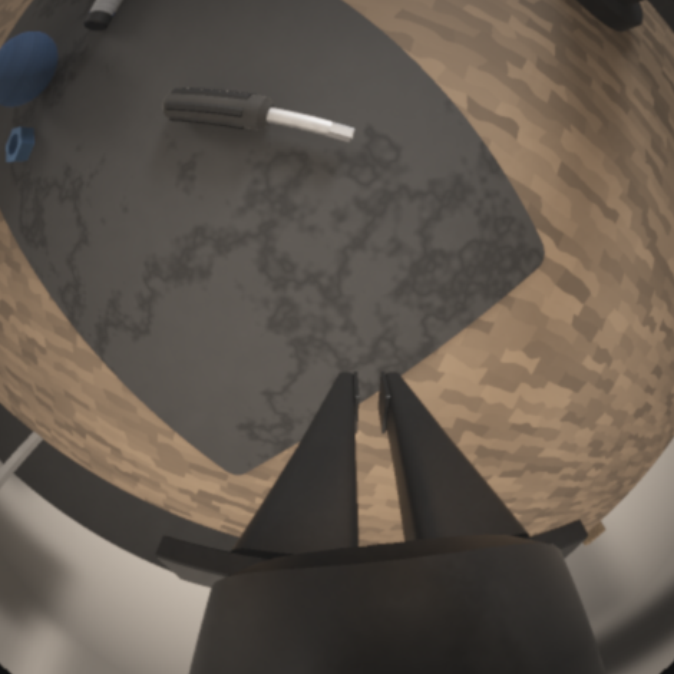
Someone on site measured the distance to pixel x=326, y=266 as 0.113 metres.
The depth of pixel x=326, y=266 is 0.113 metres.
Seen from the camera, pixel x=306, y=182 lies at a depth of 0.099 metres.
